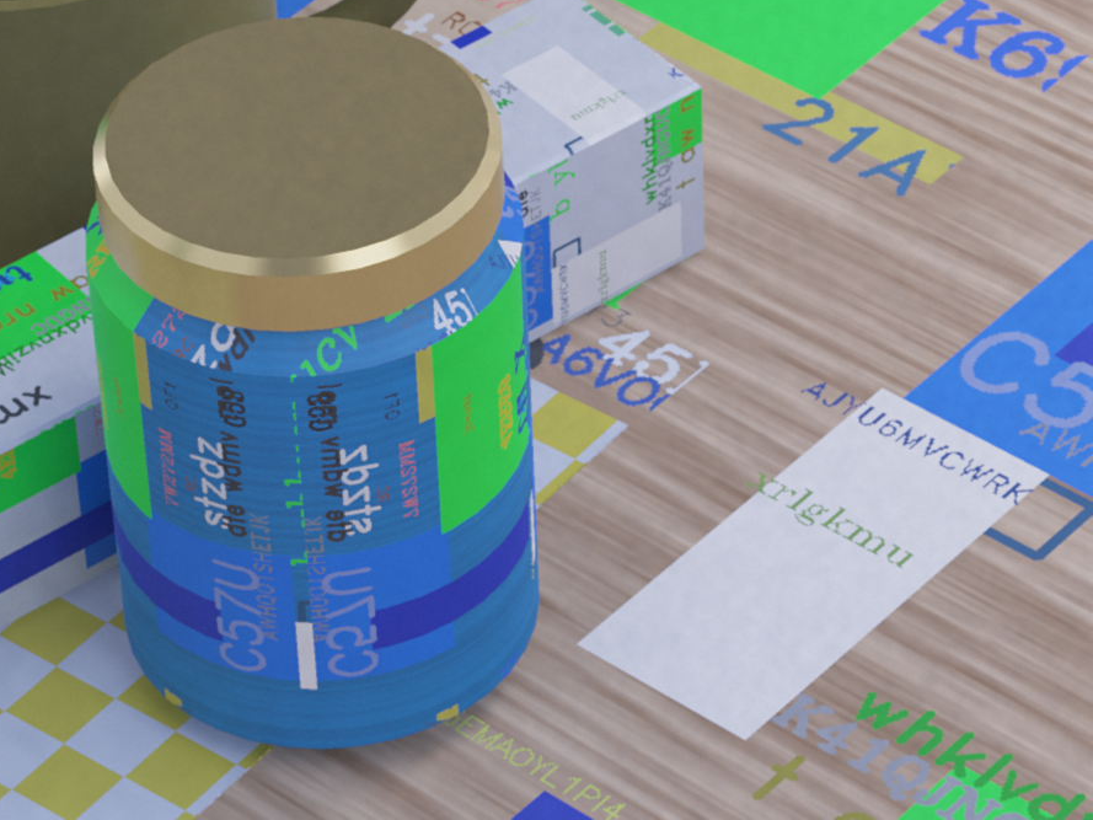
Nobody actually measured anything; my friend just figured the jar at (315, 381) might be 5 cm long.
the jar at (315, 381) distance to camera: 89 cm
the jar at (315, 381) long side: 12 cm
